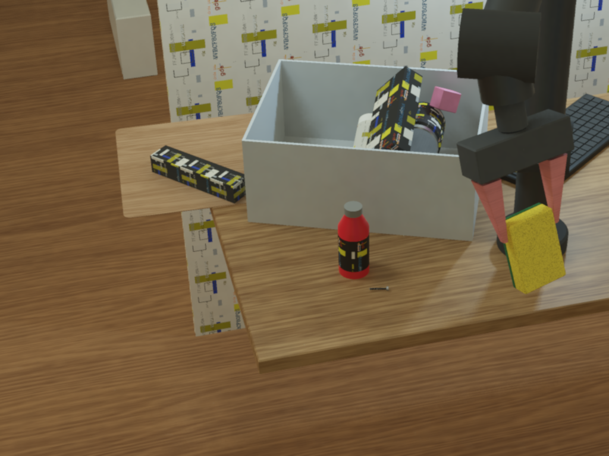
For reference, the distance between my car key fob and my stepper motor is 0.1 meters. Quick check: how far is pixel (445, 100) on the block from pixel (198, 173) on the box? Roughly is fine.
About 0.5 meters
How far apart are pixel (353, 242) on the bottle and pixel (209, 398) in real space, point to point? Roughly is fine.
About 1 meter
